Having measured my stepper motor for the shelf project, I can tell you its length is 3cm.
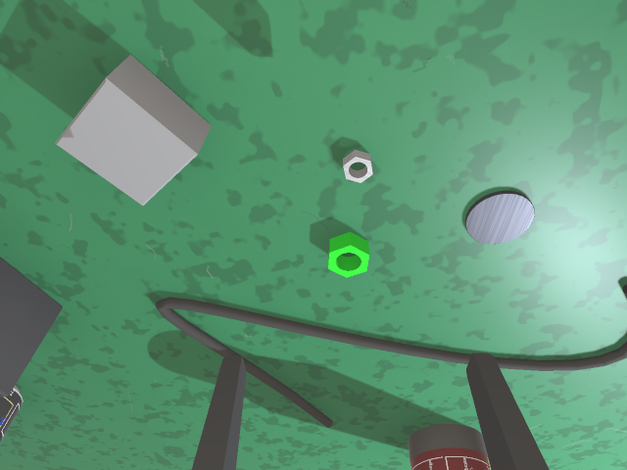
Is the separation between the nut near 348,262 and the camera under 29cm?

Yes

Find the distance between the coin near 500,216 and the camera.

17cm

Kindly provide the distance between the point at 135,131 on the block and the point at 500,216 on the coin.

13cm

